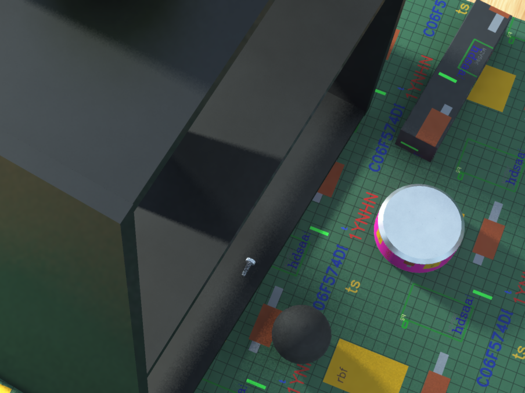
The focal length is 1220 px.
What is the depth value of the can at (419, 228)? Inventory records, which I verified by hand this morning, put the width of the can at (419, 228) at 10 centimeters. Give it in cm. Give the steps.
Physical size ≈ 10.0 cm, as given
Endpoints: (380, 209), (457, 247)
Size in the image = √((457 - 380)² + (247 - 209)²) = 86 px
Depth = focal length × physical size / size in the image = 1220 × 10.0 / 86 = 141.9 cm
